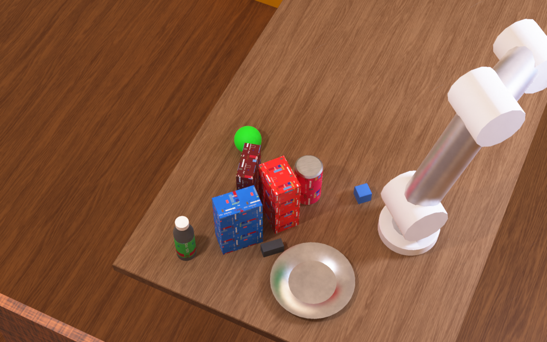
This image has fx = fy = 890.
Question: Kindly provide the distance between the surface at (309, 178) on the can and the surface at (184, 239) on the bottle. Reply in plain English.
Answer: 1ft or so.

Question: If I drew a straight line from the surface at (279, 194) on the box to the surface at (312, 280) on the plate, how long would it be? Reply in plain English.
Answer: The distance is about 0.7ft.

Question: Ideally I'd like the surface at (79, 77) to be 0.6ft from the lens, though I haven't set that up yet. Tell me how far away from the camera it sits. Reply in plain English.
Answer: About 11.6ft.

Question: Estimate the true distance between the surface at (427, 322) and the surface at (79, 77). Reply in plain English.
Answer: 6.7ft

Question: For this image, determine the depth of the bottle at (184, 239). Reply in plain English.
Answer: Around 6.5ft.

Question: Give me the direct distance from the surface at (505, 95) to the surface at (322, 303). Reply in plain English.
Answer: I'd say 2ft.

